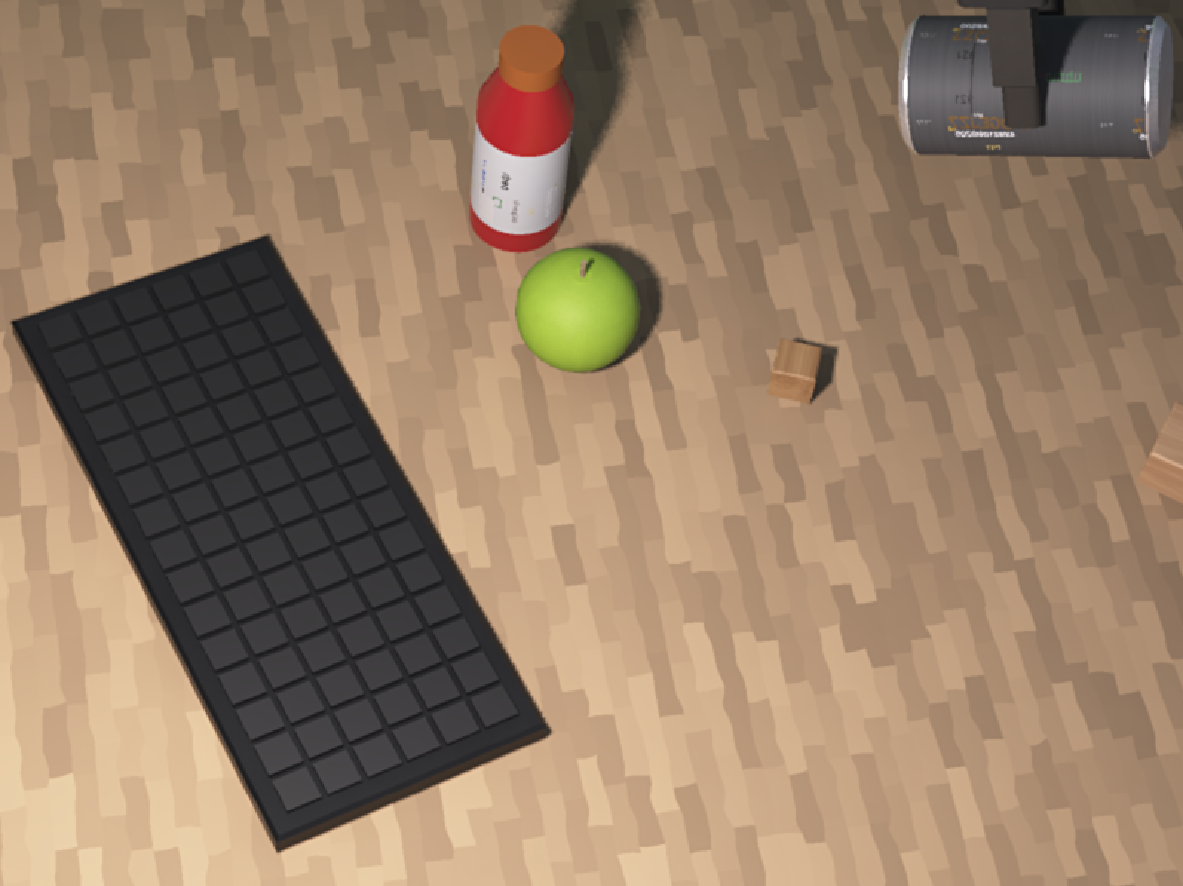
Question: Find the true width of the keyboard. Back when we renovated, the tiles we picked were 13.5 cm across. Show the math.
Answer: Distance ~ 119.2 cm
Edges: (146, 596), (397, 468)
Apparent size = sqrt((397 - 146)**2 + (596 - 468)**2) = 282 px
Focal length ~ 2600 px
Actual size = distance * apparent size / focal length = 119.2 * 282 / 2600 = 12.9 cm
